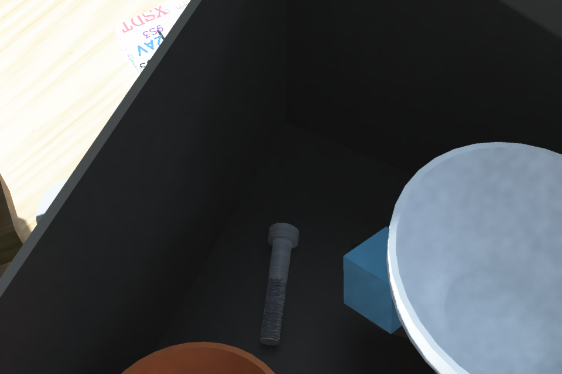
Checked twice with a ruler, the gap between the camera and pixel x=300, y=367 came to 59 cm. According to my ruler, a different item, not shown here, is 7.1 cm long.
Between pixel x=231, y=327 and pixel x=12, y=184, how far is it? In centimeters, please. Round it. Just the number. 19
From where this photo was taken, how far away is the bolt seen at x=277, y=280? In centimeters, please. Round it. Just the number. 60
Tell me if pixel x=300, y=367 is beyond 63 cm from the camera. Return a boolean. false
